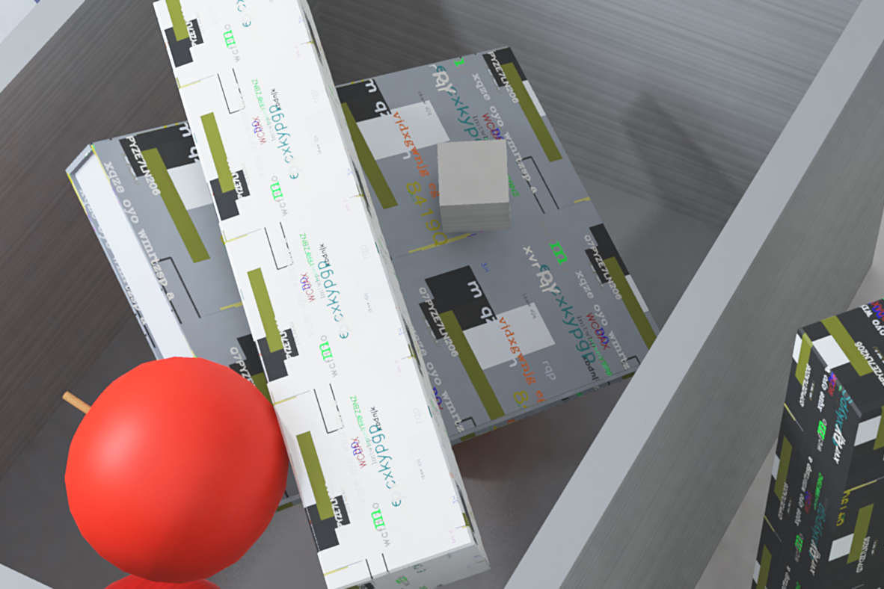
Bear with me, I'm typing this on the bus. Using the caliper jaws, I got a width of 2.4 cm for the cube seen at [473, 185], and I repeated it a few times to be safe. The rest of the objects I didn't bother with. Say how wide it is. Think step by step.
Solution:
Actual size = 2.4 cm (from the question)
No estimate is needed, so the answer is 2.4 cm.
